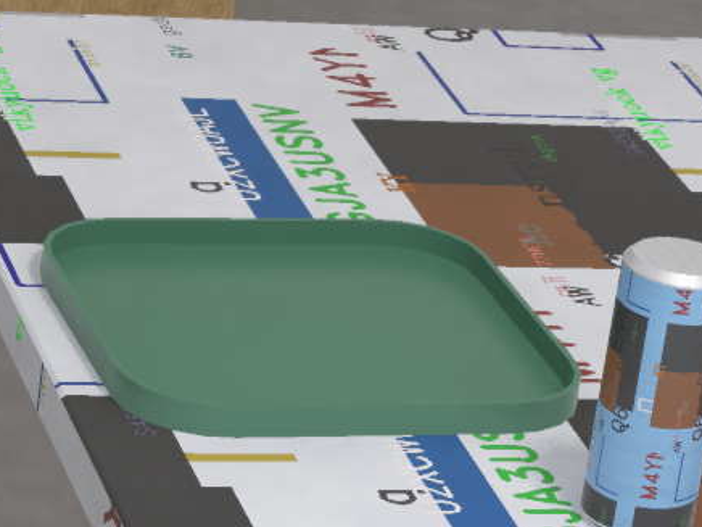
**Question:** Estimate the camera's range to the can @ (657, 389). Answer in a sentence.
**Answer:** The camera is separated from the can @ (657, 389) by 1.96 meters.

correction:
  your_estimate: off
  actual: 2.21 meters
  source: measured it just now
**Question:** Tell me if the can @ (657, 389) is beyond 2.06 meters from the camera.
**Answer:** Yes

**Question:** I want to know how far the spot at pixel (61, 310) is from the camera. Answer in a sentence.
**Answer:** Seen from the camera, the spot at pixel (61, 310) lies at a depth of 2.42 meters.

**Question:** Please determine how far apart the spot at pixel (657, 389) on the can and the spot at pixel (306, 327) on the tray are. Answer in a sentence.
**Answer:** Going straight from the spot at pixel (657, 389) on the can to the spot at pixel (306, 327) on the tray covers 0.3 meters.

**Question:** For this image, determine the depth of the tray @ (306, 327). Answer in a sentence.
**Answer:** The tray @ (306, 327) sits 2.44 meters from the camera.

